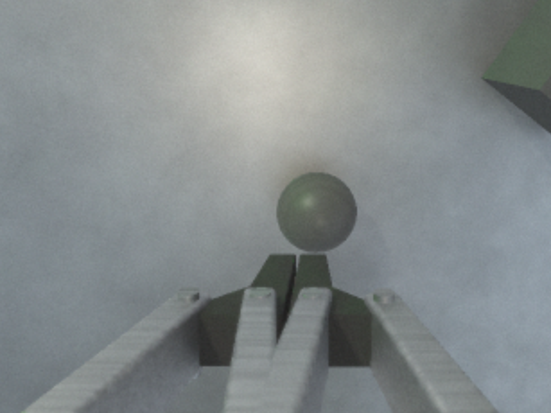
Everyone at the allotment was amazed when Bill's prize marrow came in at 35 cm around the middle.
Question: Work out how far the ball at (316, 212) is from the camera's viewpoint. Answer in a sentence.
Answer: The depth is 23.3 cm.

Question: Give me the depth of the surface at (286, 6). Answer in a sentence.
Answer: It's 23.8 cm away.

